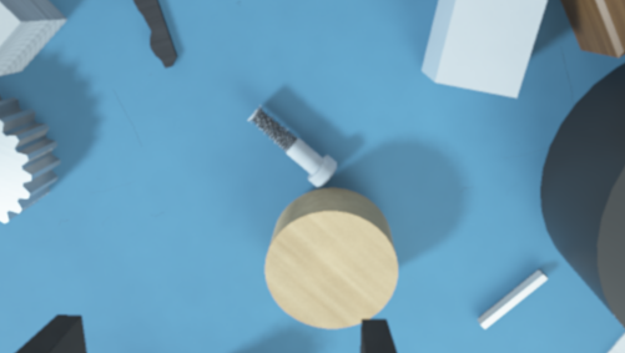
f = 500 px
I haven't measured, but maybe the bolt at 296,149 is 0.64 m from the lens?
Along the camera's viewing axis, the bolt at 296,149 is 0.19 m out.
